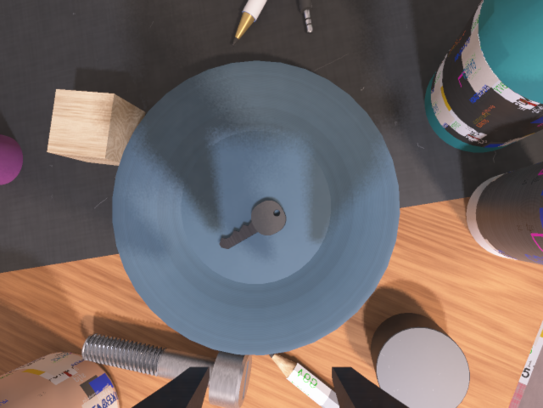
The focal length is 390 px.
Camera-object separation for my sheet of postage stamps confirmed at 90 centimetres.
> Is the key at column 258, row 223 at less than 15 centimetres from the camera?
Nope
